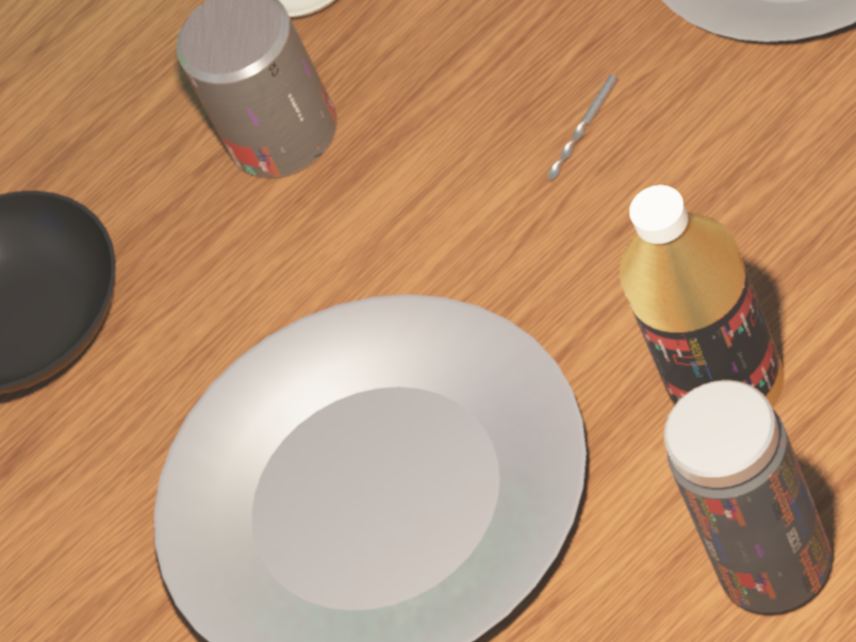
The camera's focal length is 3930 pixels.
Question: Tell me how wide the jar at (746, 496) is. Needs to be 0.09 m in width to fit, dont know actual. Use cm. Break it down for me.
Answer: Distance from the camera ≈ 215.1 cm
Edges: (692, 518), (802, 474)
Apparent size = √((802 − 692)² + (518 − 474)²) = 118 px
True size = distance from the camera × apparent size / focal length = 215.1 × 118 / 3930 = 6.5 cm
